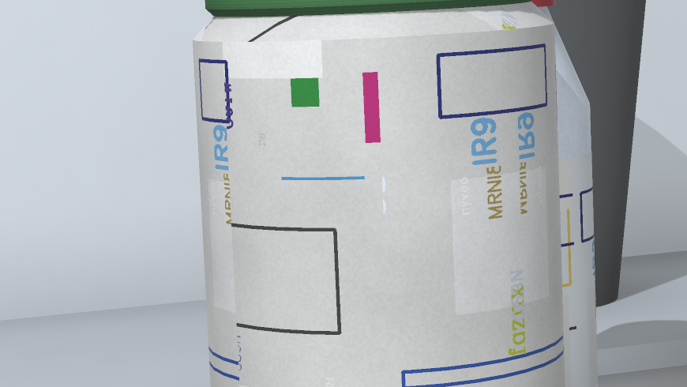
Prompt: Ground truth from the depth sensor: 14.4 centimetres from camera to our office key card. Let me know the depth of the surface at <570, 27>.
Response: Roughly 66.1 centimetres.

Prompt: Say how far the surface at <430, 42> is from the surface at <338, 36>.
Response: Roughly 2 centimetres.

